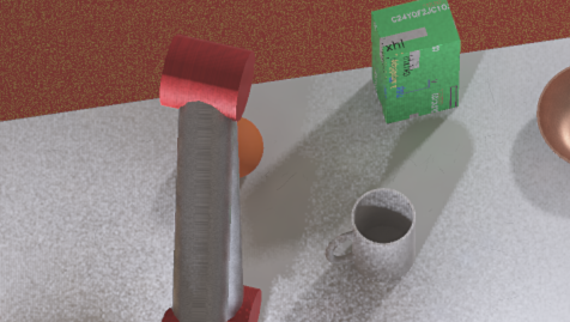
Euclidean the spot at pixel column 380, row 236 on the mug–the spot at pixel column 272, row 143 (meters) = 0.19
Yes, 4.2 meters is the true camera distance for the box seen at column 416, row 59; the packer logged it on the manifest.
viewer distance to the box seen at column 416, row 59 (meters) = 4.2
